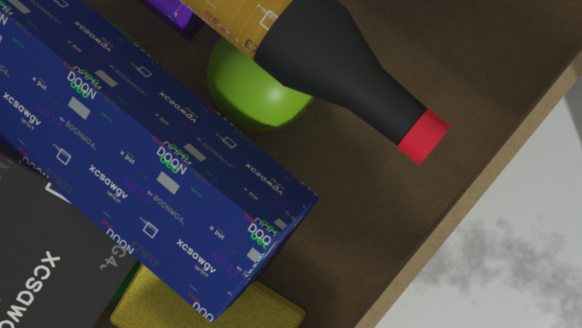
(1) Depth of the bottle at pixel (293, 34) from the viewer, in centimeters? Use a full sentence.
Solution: The camera sees the bottle at pixel (293, 34) at a depth of 61.5 cm.
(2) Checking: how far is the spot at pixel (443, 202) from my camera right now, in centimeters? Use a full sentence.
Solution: The camera is separated from the spot at pixel (443, 202) by 73.2 cm.
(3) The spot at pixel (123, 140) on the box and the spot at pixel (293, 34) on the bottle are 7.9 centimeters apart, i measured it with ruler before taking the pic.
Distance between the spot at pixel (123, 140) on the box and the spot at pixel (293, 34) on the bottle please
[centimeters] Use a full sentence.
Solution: The direct distance between the spot at pixel (123, 140) on the box and the spot at pixel (293, 34) on the bottle works out to 7.9 cm.
